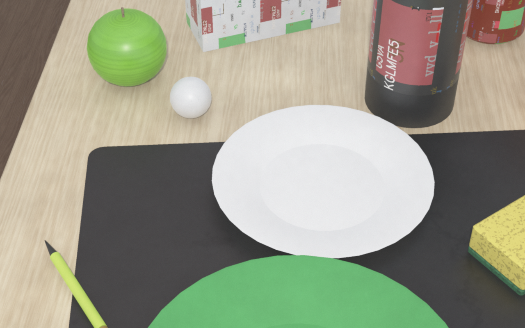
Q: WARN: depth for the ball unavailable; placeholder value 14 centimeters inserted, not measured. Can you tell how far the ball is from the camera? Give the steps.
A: True span: about 3.9 cm
Opposite edges: (175, 82), (205, 112)
Span in pixels = sqrt((205 - 175)^2 + (112 - 82)^2) = 42 px
Focal length: about 930 px
Distance from the camera = focal length * true span / span in pixels = 930 * 3.9 / 42 = 86.4 cm
